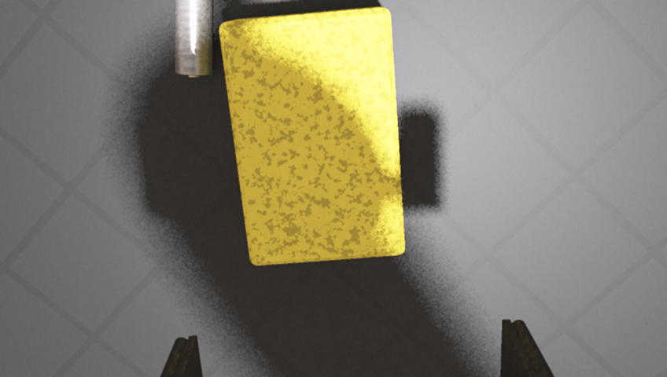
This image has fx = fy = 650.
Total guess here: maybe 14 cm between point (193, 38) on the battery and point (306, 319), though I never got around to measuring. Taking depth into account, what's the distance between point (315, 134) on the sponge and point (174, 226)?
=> Just about 8.6 cm.
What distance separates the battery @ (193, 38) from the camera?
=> Around 24.8 cm.
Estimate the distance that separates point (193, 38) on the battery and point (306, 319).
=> roughly 13.3 cm
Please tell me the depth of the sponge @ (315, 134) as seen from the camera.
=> About 23.9 cm from the camera.
